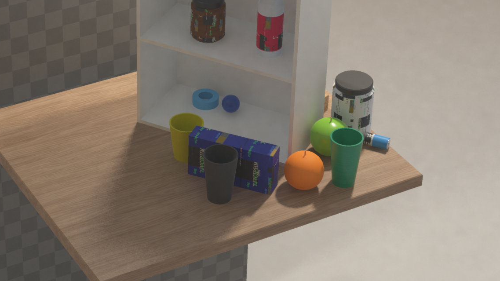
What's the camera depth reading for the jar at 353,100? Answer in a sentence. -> It's roughly 3.26 meters from the lens.
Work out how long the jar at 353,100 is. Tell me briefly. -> Approximately 0.12 meters.
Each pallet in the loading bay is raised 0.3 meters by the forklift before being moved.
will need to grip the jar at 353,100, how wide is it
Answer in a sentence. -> That'd be about 0.09 meters.
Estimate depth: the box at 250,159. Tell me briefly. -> Estimated at 3.13 meters.
